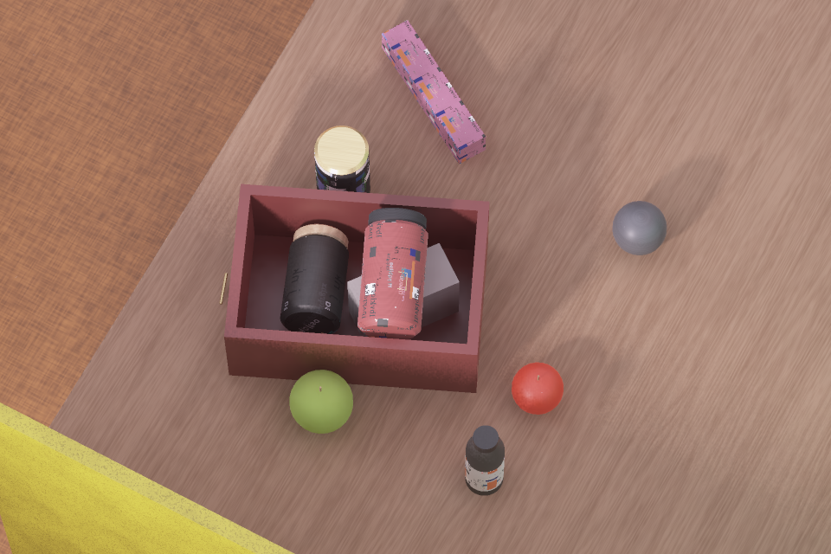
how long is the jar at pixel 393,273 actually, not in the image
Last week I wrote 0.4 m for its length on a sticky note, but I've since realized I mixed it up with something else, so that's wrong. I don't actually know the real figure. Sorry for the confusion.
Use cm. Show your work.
Distance from the camera ≈ 441.4 cm
Opposite edges: (388, 338), (398, 208)
Span in the image = sqrt((398 - 388)^2 + (338 - 208)^2) = 130 px
Focal length ≈ 3730 px
Physical span = distance from the camera * span in the image / focal length = 441.4 * 130 / 3730 = 15.4 cm
